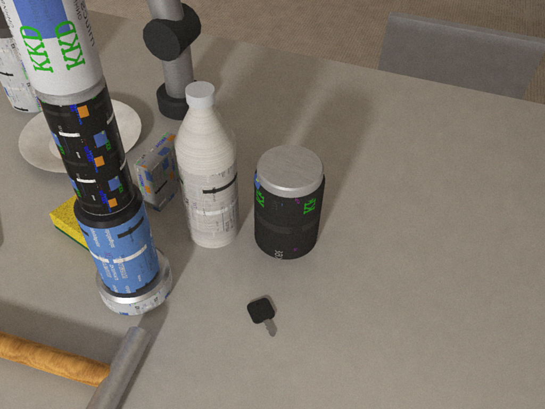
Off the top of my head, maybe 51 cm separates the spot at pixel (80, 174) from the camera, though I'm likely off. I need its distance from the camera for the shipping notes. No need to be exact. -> Seen from the camera, the spot at pixel (80, 174) lies at a depth of 42 cm.
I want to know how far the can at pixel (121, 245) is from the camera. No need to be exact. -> The can at pixel (121, 245) has a depth from the camera of 48 cm.
